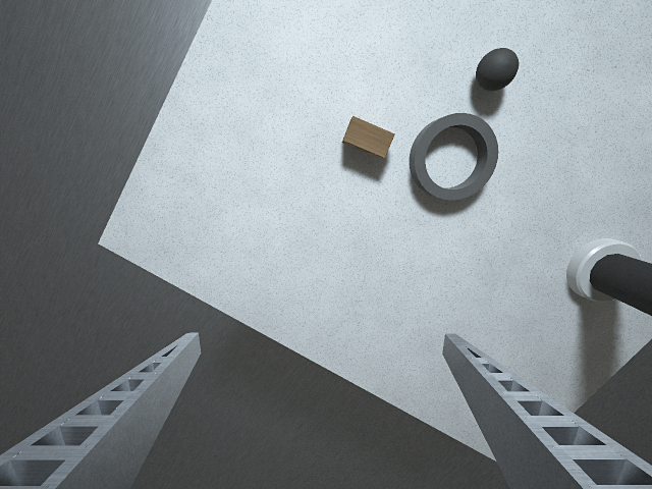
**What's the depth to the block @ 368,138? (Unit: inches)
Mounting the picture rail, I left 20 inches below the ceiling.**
The camera is 13.6 inches from the block @ 368,138.

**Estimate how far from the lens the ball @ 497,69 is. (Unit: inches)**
12.7 inches, roughly.

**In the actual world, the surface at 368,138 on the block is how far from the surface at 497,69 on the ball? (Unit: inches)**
I get 6.1 inches.

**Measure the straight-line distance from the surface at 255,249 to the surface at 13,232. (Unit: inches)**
Around 57.1 inches.

